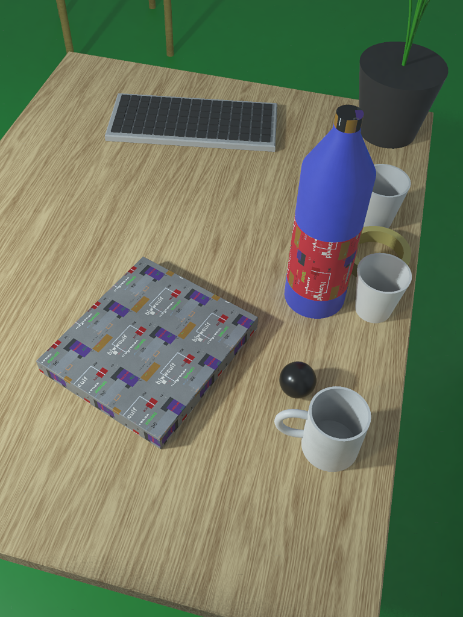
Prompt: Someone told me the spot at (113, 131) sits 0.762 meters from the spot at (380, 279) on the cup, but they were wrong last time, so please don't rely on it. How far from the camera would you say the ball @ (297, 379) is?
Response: Looks like 0.809 meters.

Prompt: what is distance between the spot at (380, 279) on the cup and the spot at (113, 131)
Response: About 0.548 meters.

